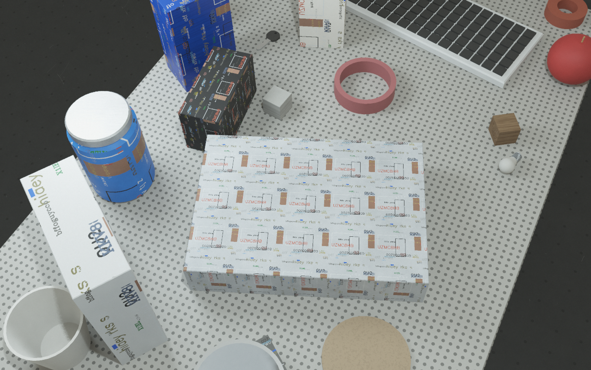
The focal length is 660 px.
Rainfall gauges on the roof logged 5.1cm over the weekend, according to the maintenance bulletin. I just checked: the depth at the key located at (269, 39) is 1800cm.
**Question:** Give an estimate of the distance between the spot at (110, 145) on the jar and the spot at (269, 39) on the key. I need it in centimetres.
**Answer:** Roughly 36.8cm

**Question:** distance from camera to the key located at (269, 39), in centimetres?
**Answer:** I think there's been a mix-up: it looks like 106.5cm, not 1800cm.

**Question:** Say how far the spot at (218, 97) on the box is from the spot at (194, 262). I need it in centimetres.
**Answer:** Roughly 23.8cm

